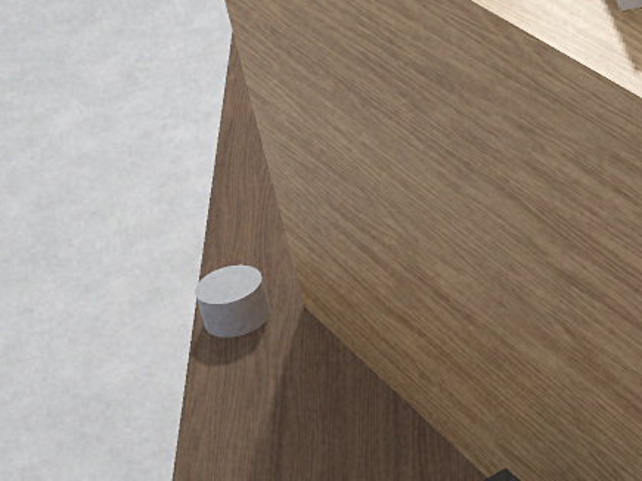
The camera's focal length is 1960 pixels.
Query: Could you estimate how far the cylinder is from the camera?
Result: roughly 1.25 meters
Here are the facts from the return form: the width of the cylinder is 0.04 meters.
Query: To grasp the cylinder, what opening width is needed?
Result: 0.04 meters
